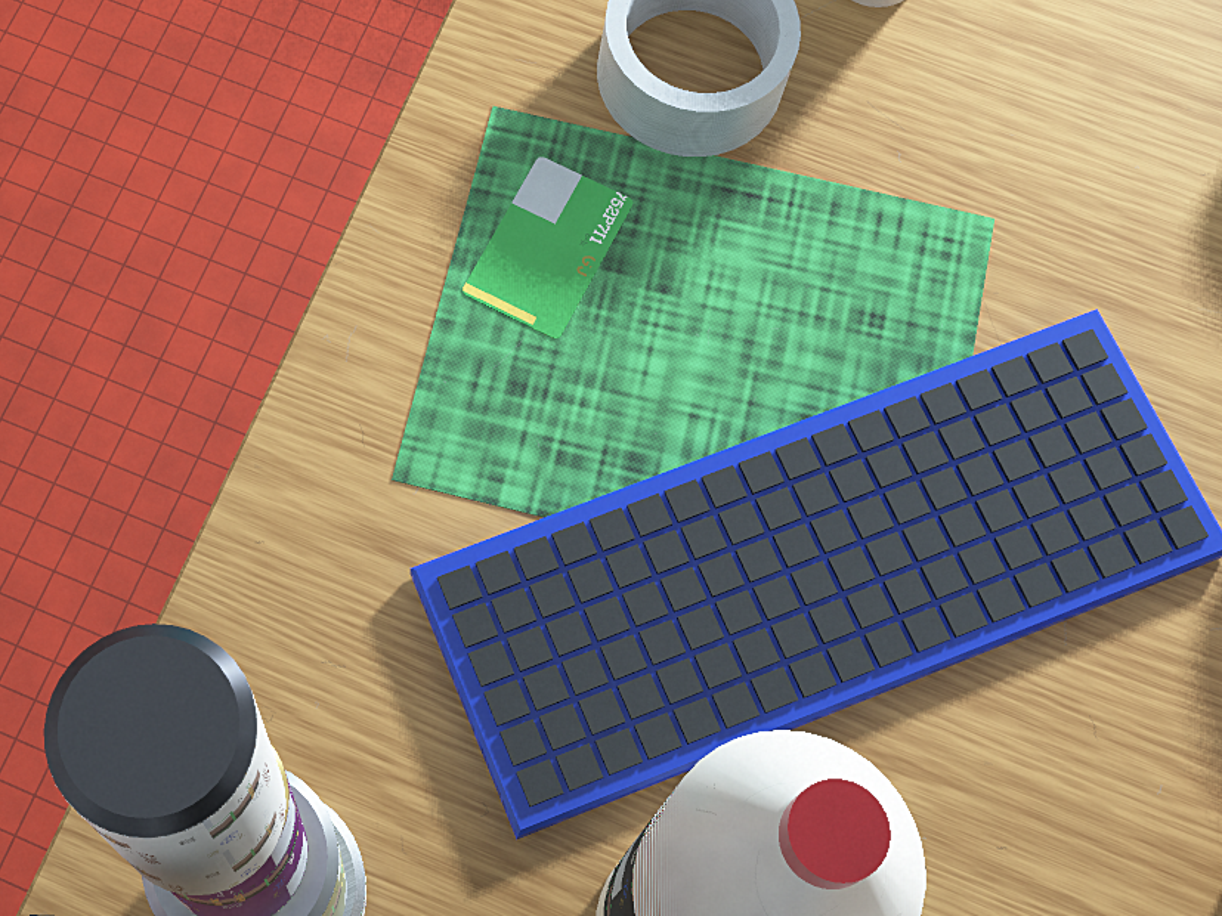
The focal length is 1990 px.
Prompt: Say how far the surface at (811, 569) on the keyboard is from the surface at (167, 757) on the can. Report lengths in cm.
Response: 49 cm

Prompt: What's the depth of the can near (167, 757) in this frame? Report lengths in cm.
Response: 49 cm

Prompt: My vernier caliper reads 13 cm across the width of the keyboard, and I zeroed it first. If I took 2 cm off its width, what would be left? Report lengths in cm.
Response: 11 cm

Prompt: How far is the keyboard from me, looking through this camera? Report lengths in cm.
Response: 92 cm

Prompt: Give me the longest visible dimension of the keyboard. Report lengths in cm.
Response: 36 cm

